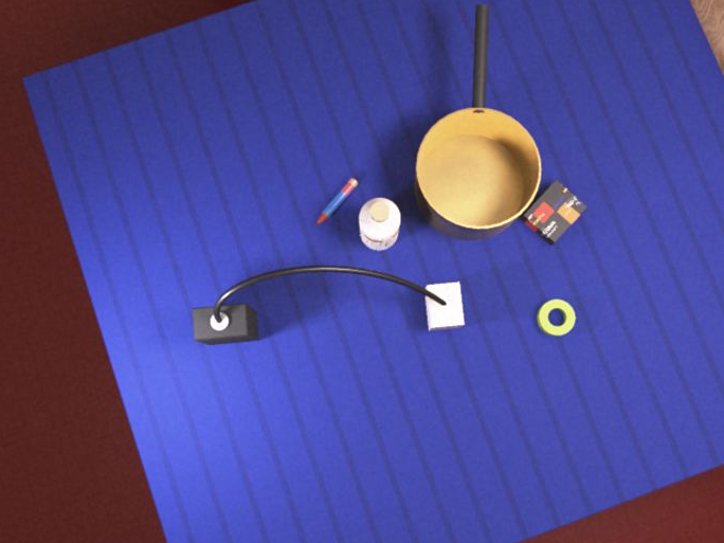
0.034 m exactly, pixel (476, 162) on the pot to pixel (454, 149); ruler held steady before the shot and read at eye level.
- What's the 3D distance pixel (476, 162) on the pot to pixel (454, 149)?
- 0.034 m
